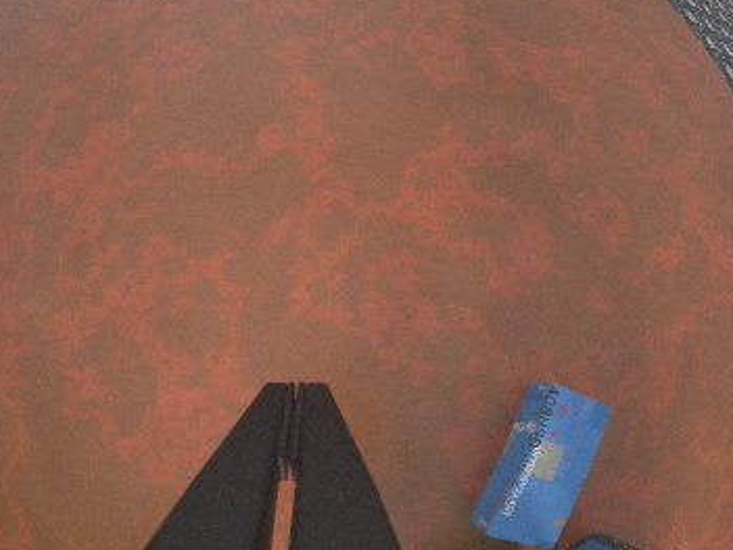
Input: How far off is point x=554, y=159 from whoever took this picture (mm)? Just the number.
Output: 231
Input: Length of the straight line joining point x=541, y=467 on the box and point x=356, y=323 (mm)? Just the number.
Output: 120
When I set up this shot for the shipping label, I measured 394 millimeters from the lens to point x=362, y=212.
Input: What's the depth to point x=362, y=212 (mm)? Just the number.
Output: 394
